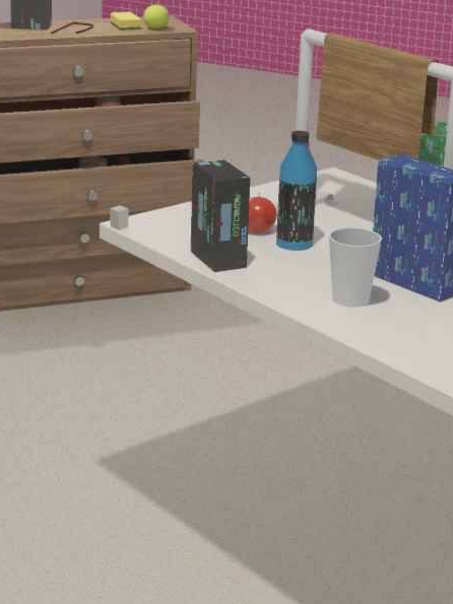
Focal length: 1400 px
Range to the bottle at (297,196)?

about 240 centimeters

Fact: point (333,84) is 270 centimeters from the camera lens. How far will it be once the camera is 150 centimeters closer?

120 centimeters

